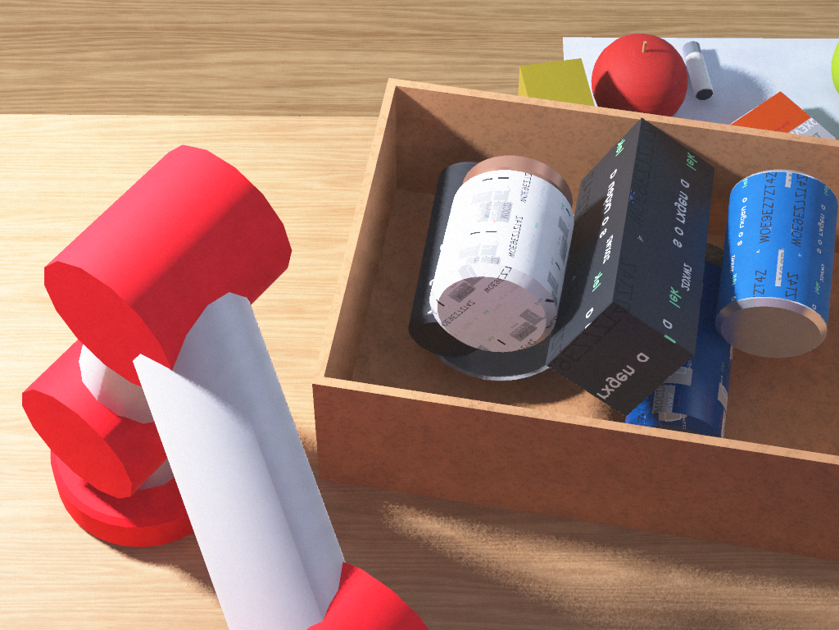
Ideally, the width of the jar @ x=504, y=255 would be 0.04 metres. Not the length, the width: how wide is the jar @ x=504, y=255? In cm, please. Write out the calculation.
Depth ≈ 129.5 cm
Edges: (444, 238), (565, 268)
Span in pixels = √((565 - 444)² + (268 - 238)²) = 125 px
Focal length ≈ 2000 px
Physical span = depth × span in pixels / focal length = 129.5 × 125 / 2000 = 8.1 cm
